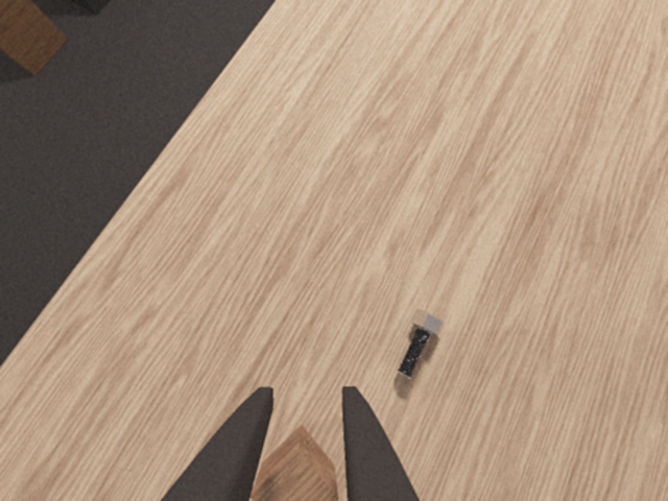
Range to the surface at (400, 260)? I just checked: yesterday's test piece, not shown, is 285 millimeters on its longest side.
216 millimeters
